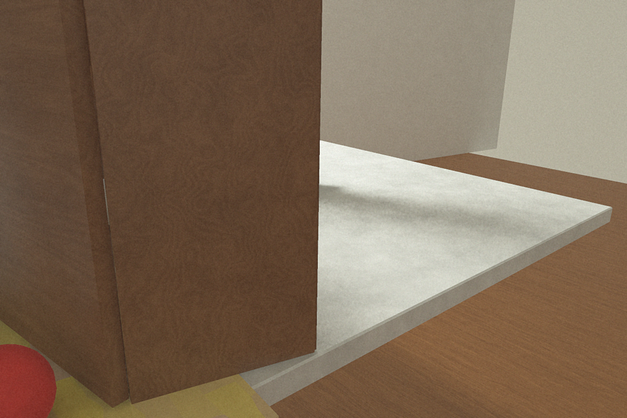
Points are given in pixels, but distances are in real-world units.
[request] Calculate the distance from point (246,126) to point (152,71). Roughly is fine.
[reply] About 0.07 metres, straight-line.
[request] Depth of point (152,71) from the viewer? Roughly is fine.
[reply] It's 0.34 metres away.
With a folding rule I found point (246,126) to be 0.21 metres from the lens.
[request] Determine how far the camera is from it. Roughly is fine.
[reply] It's 0.21 metres away.
